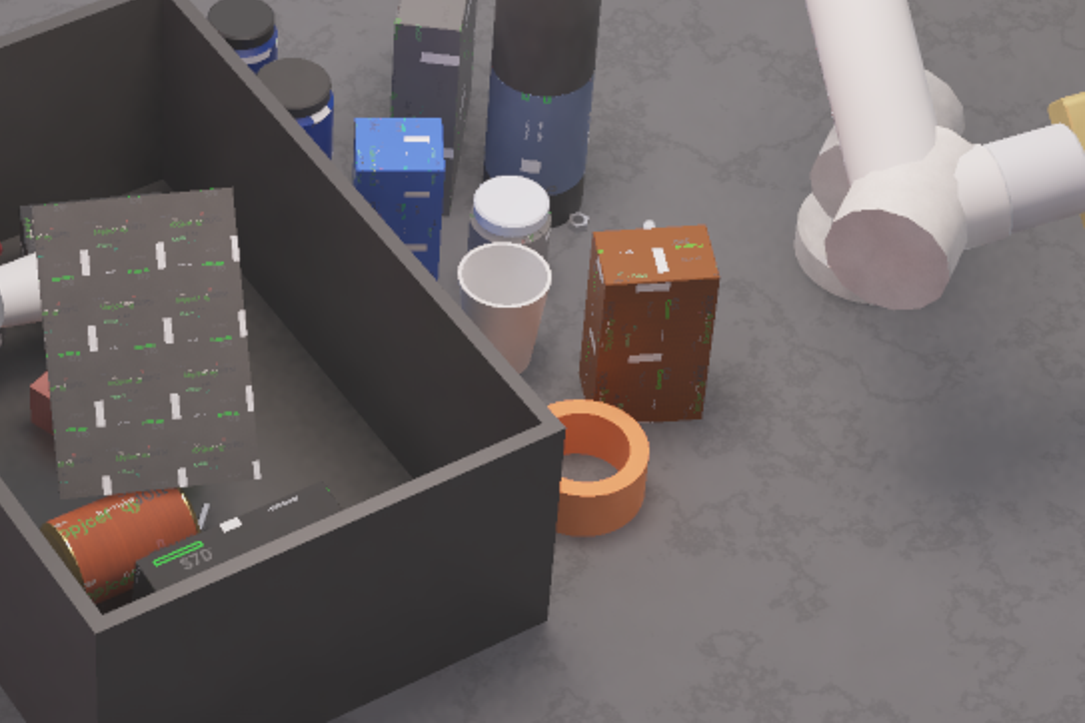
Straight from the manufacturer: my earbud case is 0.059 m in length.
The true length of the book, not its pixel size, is 0.23 m.
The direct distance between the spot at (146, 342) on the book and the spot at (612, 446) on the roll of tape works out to 0.4 m.
